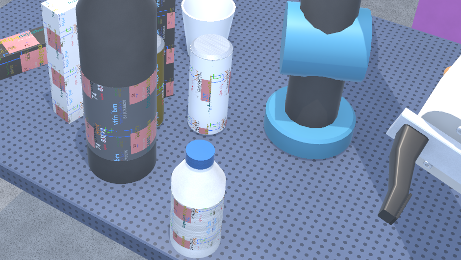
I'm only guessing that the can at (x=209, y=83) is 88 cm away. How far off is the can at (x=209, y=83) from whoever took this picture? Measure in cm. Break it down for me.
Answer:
True span ≈ 5.2 cm
Edge pixels: (188, 83), (229, 85)
Span in pixels = √((229 − 188)² + (85 − 83)²) = 41 px
Focal length ≈ 690 px
Depth = focal length × true span ÷ span in pixels = 690 × 5.2 ÷ 41 = 87.5 cm
